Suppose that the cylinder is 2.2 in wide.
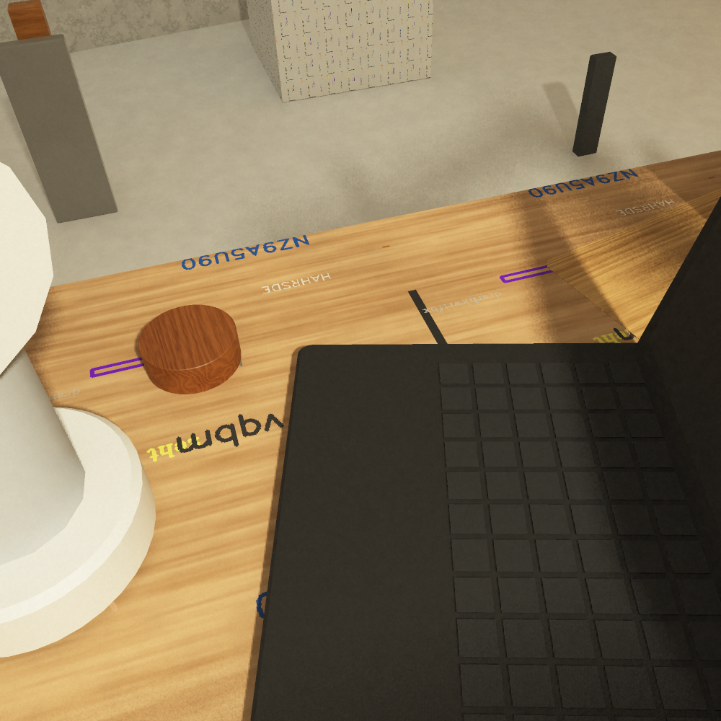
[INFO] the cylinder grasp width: 2.2 in
